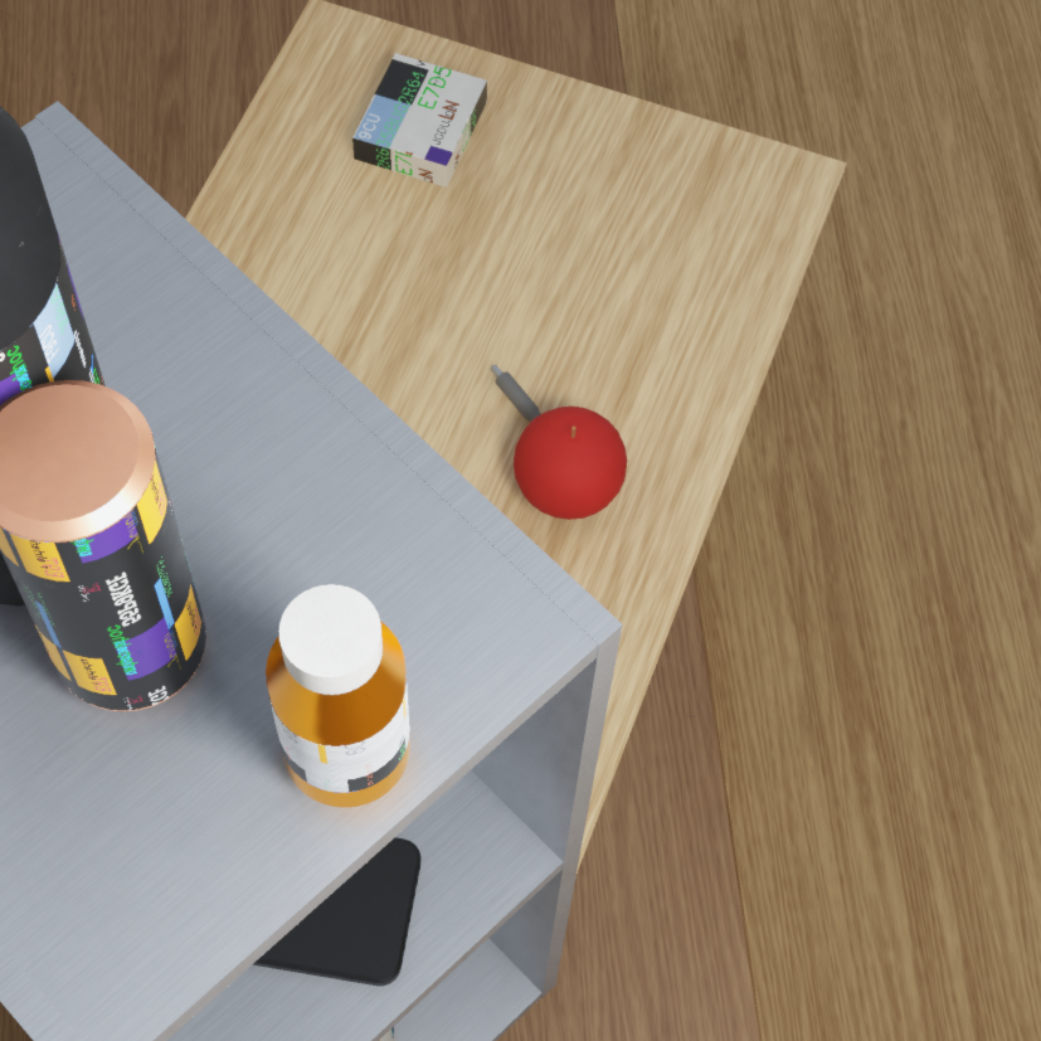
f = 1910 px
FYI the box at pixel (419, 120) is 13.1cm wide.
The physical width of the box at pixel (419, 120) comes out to 13.1cm.
